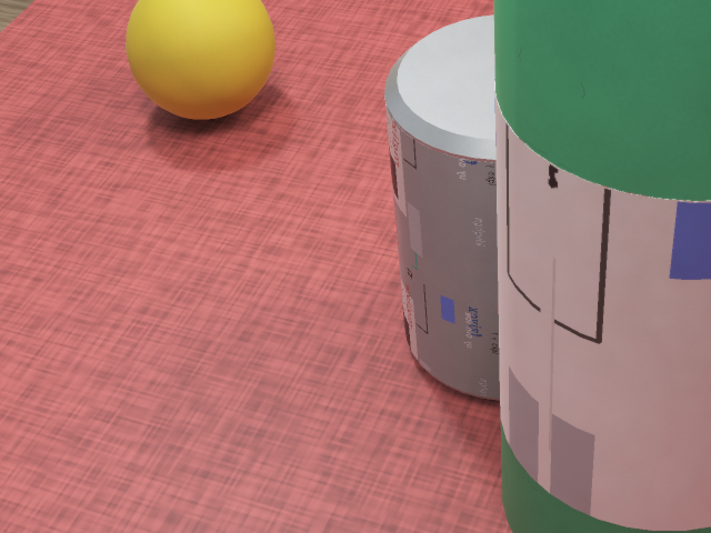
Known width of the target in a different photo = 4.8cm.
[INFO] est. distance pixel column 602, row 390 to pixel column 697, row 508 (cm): 5
